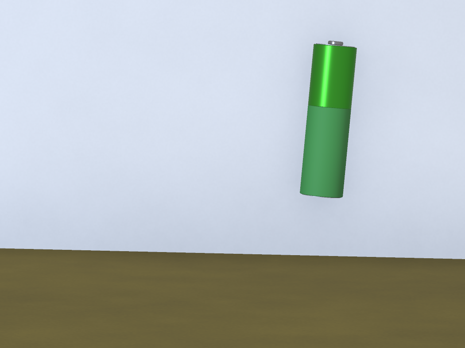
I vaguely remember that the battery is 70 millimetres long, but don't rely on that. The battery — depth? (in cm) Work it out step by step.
Physical span ≈ 5.1 cm
Edge pixels: (321, 196), (335, 41)
Span in pixels = √((335 - 321)² + (196 - 41)²) = 156 px
Focal length ≈ 1810 px
Depth = focal length · physical span / span in pixels = 1810 · 5.1 / 156 = 59.2 cm
